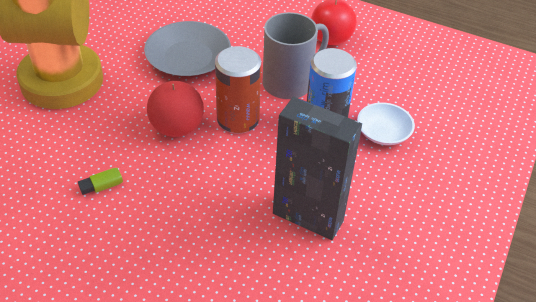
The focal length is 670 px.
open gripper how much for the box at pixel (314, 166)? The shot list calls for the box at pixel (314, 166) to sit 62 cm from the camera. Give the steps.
Distance ≈ 83.9 cm
Edge pixels: (275, 161), (352, 176)
Span in pixels = √((352 - 275)² + (176 - 161)²) = 78 px
Actual span = distance × span in pixels / focal length = 83.9 × 78 / 670 = 9.8 cm
